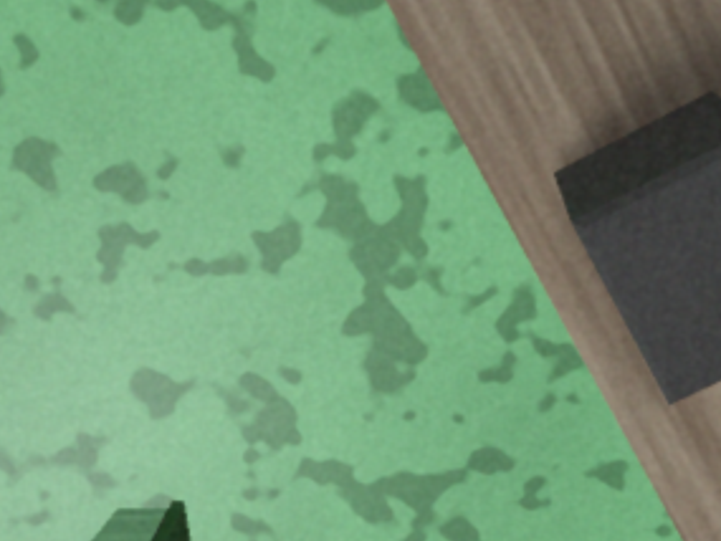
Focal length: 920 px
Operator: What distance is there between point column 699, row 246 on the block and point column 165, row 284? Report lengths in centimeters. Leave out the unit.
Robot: 8.4
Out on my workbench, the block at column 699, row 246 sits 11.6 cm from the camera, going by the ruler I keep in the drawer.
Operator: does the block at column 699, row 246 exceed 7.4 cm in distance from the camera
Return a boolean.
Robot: true
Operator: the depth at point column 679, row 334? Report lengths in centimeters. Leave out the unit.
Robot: 12.1
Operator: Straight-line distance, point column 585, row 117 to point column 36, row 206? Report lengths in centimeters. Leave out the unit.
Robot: 8.6
